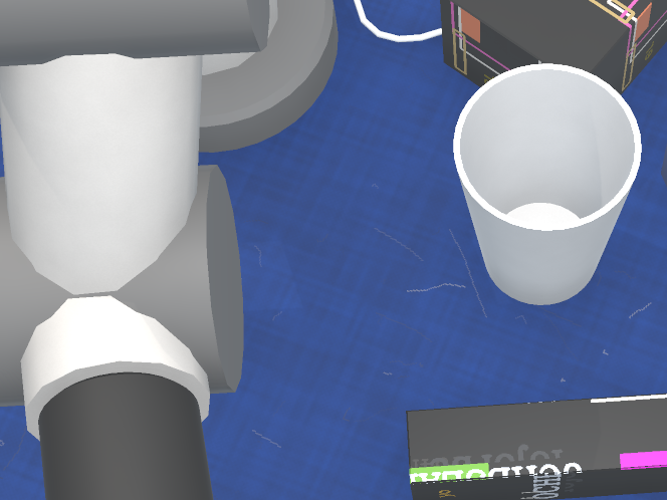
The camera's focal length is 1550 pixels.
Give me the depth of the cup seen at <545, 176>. Depth: 81.6 centimetres.
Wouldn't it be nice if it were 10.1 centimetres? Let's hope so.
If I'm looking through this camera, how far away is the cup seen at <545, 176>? 81.6 centimetres.
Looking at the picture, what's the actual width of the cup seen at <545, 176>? 8.4 centimetres, roughly.
